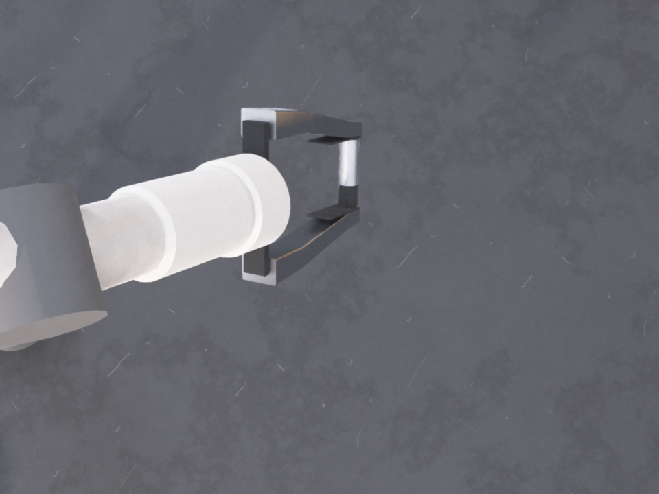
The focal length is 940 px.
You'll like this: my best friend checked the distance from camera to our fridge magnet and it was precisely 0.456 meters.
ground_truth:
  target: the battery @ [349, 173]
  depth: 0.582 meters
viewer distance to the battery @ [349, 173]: 0.582 meters
